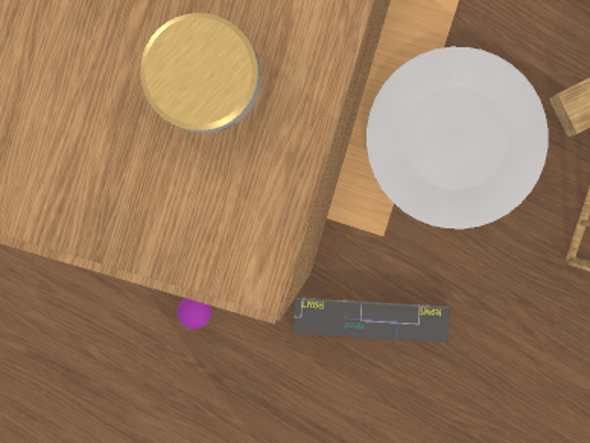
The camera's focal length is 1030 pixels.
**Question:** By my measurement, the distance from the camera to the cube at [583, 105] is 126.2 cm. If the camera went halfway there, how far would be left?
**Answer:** That would be 63.1 cm.

